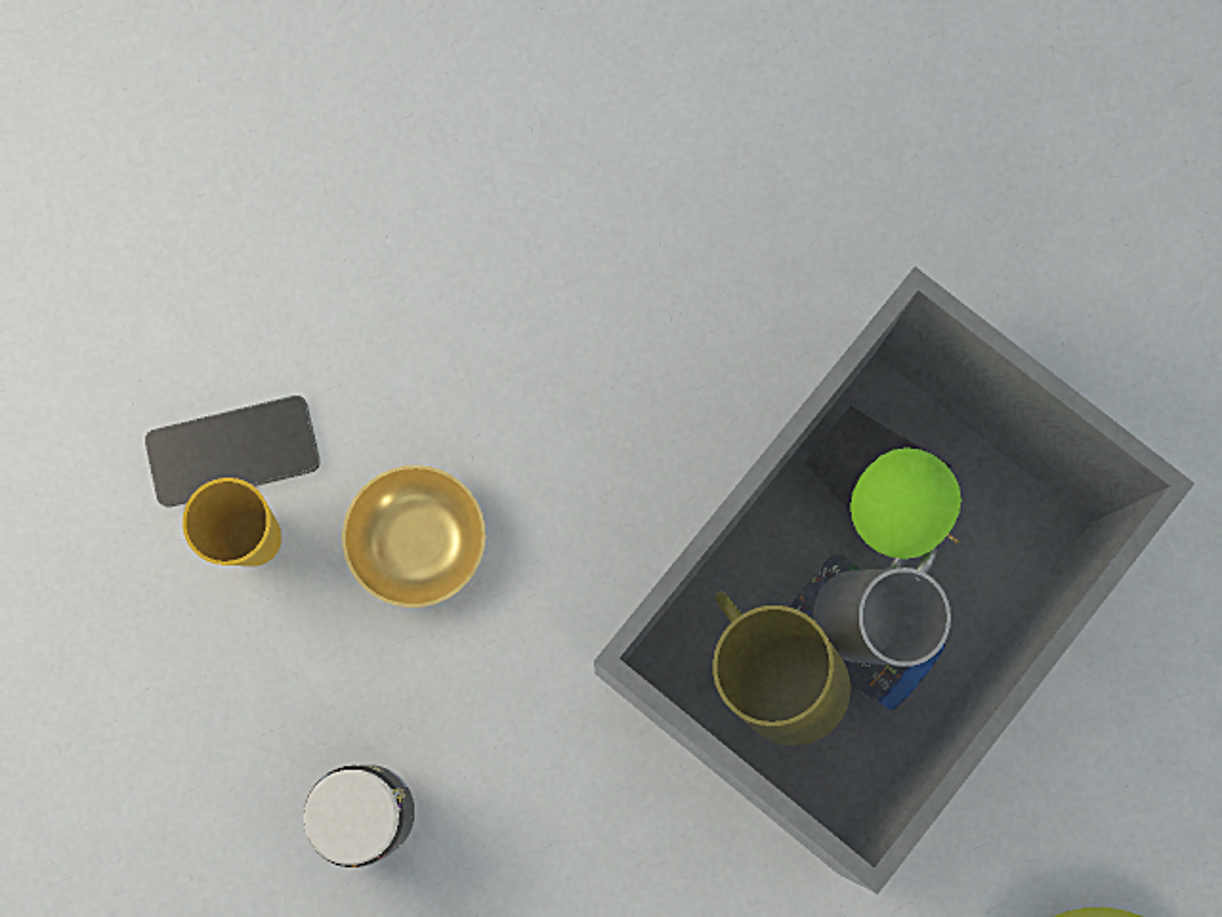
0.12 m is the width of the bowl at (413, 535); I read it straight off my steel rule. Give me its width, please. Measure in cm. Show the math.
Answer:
Physical size ≈ 12.0 cm (from the question)
So the width is 12.0 cm.
